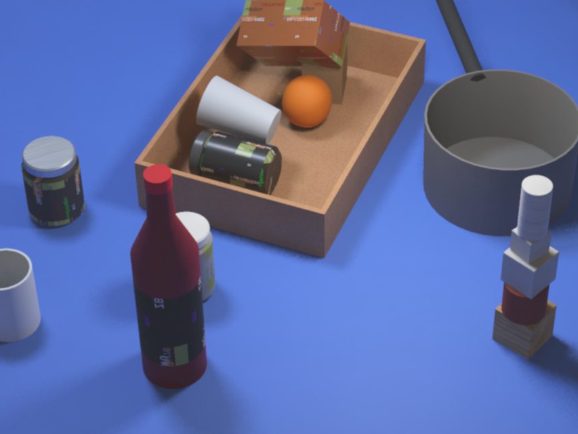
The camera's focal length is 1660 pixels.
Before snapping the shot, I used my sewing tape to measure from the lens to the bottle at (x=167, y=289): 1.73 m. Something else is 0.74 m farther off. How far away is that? 2.47 m.
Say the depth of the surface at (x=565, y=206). About 2.03 m.
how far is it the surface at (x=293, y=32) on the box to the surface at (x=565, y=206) About 0.4 m.
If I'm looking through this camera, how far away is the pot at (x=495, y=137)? About 2.13 m.
